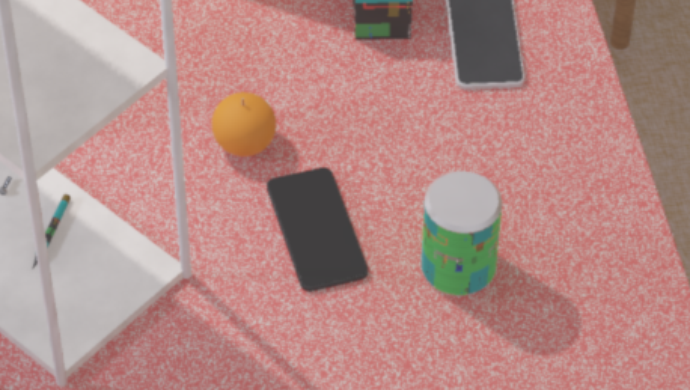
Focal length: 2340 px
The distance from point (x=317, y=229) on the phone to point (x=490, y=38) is 1ft.
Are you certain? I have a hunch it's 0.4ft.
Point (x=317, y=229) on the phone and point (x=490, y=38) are 1ft apart.
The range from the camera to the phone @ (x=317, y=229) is 7.6ft.
